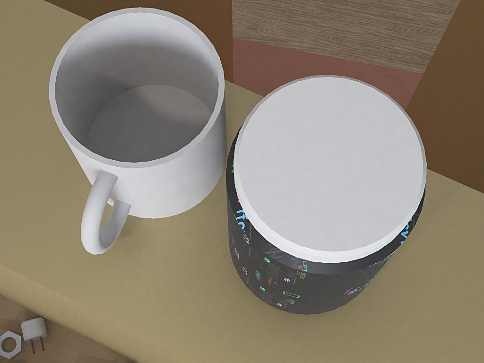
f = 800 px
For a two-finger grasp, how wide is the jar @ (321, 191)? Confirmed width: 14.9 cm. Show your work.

Physical size ≈ 14.9 cm (given)
No estimate is needed, so the answer is 14.9 cm.
